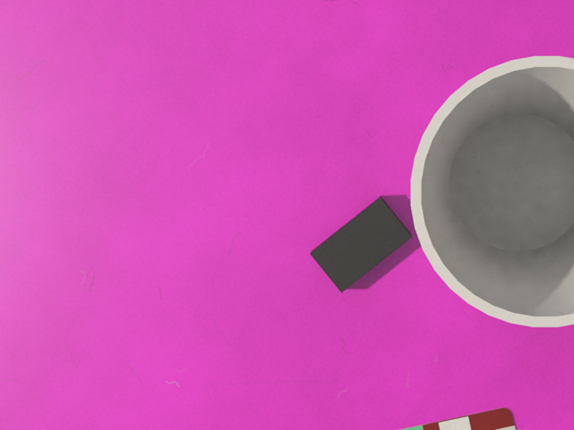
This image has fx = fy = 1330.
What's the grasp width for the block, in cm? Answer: 1.7 cm
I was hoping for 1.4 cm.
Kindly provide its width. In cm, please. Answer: 1.7 cm
